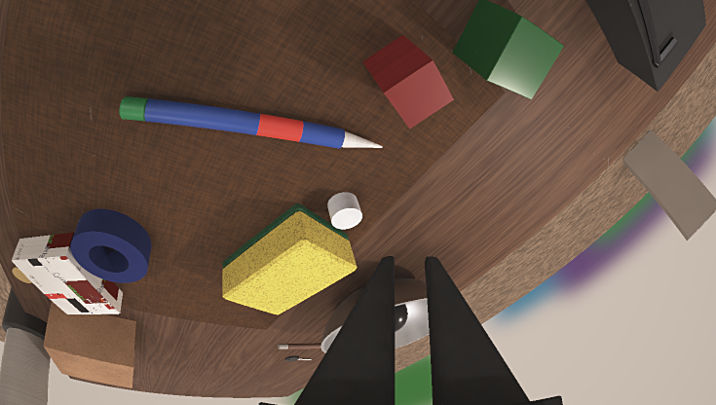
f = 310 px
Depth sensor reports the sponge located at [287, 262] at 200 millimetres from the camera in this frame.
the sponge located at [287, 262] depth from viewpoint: 200 millimetres
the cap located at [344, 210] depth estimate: 206 millimetres
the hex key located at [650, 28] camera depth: 101 millimetres
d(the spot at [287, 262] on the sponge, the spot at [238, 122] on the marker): 97 millimetres
